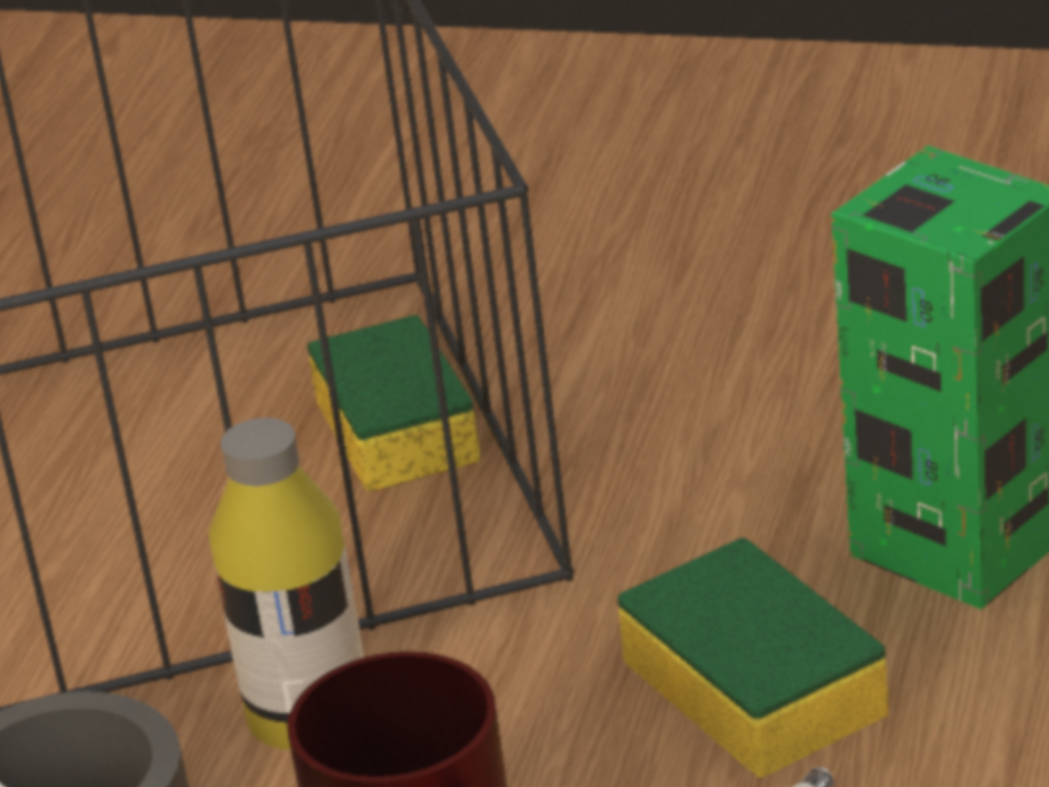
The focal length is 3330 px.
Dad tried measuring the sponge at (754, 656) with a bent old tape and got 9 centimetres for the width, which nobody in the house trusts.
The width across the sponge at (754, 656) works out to 8 centimetres.
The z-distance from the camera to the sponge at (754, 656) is 139 centimetres.
